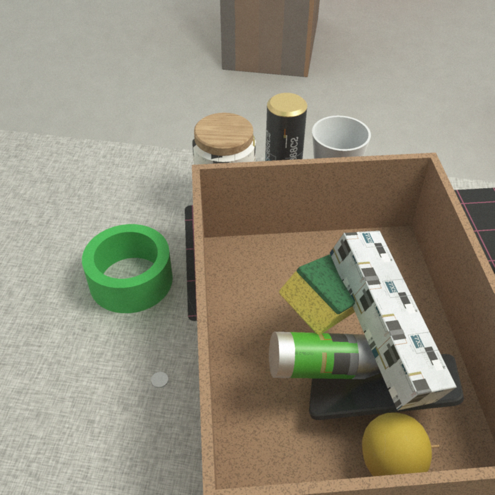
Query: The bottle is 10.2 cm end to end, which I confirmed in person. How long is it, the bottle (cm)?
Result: 10.2 centimetres
